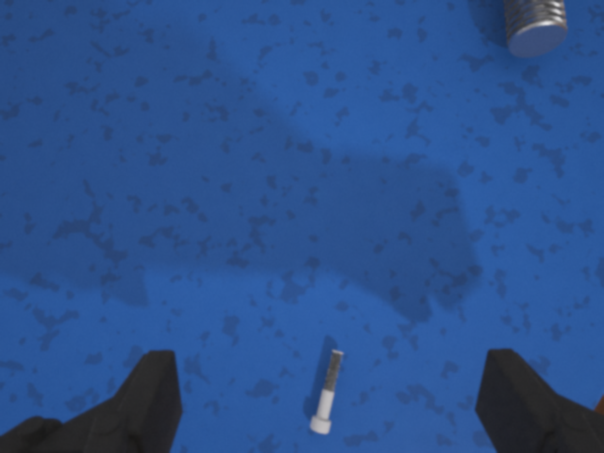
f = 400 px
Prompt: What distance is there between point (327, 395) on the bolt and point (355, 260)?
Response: 48mm.

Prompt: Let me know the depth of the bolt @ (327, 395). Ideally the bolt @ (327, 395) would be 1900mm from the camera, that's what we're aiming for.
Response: 132mm.

